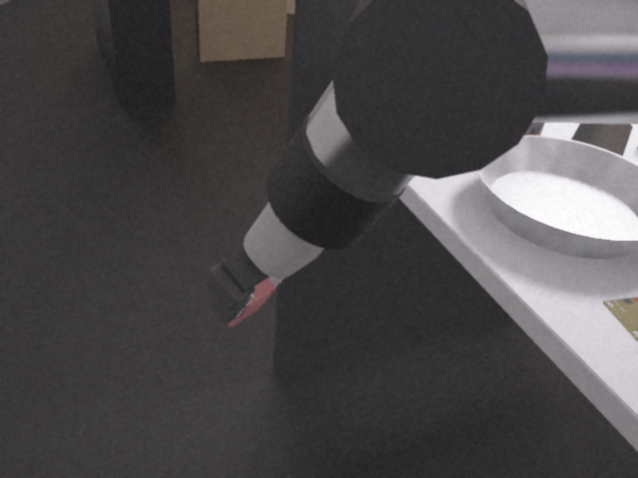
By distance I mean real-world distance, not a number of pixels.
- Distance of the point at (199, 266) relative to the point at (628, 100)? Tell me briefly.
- Close to 166 cm.
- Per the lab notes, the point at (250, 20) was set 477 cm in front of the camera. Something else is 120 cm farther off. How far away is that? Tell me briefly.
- That would be 597 cm.
